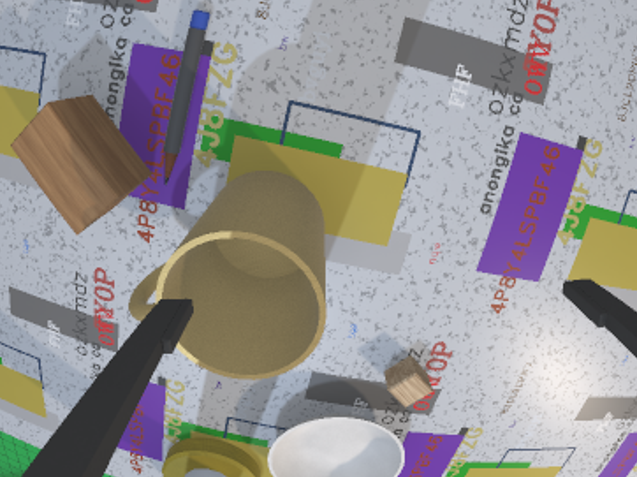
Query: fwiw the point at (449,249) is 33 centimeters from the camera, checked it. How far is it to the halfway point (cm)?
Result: It works out to 16.5 centimeters.
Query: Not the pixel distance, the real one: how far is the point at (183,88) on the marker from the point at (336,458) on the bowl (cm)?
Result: It comes to 34.7 centimeters.
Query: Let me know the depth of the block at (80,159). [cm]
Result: 24.4 centimeters.
